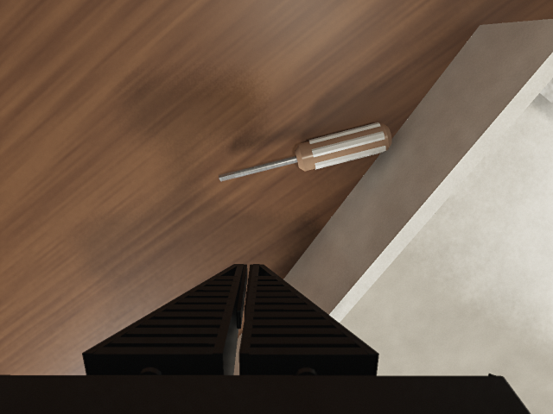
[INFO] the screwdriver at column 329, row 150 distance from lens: 0.24 m
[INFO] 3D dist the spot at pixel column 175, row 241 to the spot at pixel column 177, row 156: 0.063 m
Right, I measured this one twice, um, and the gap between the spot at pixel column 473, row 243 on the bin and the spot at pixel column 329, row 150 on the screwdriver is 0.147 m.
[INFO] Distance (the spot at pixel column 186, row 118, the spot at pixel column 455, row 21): 0.188 m
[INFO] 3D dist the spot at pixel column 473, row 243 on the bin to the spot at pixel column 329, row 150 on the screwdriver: 0.147 m
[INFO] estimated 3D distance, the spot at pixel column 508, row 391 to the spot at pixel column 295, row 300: 0.063 m
